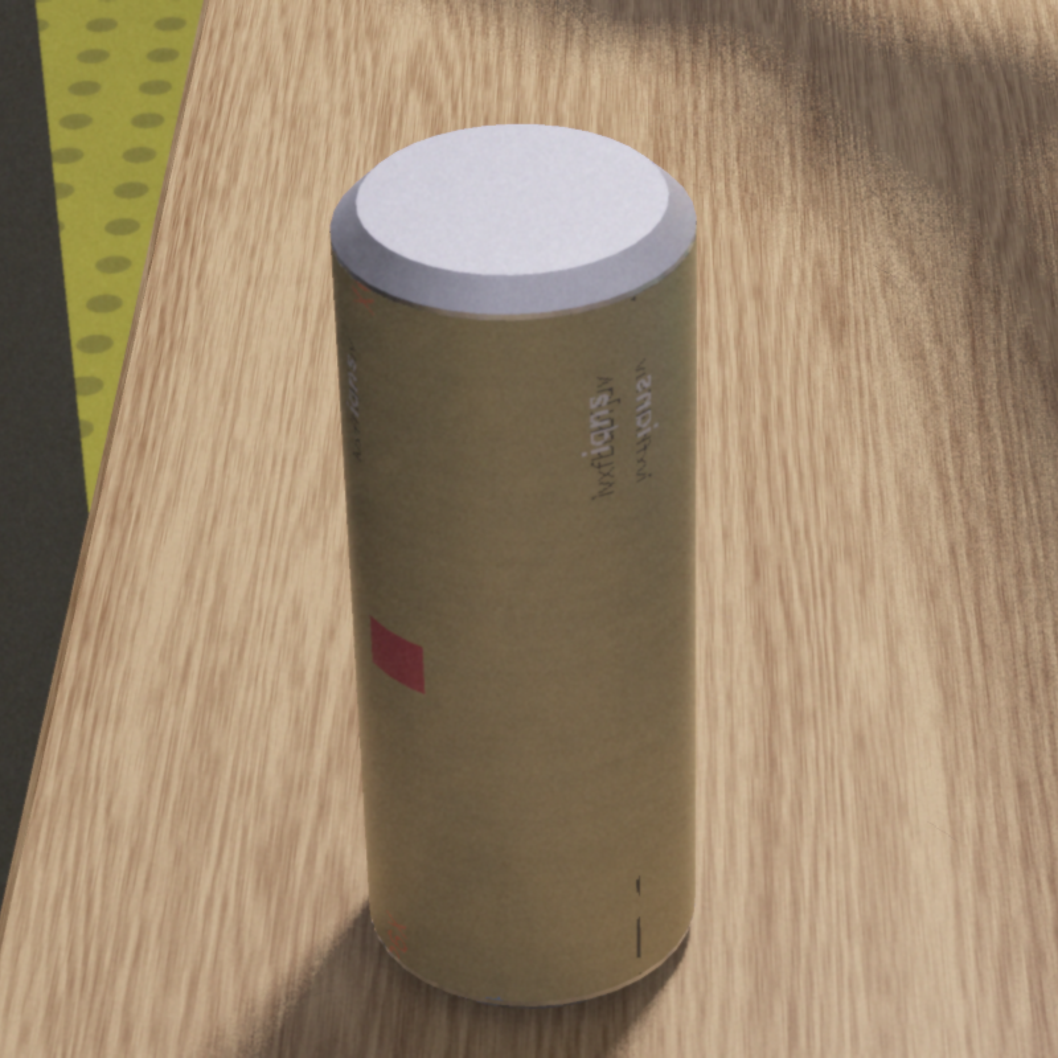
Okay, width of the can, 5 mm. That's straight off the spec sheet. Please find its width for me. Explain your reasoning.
5 mm can't be right, so I'll go by the picture.
Distance from the camera ≈ 57.2 cm
Edges: (349, 566), (696, 566)
Span in pixels = 696 - 349 = 347 px
Focal length ≈ 3810 px
True span = distance from the camera × span in pixels / focal length = 57.2 × 347 / 3810 = 5.2 cm
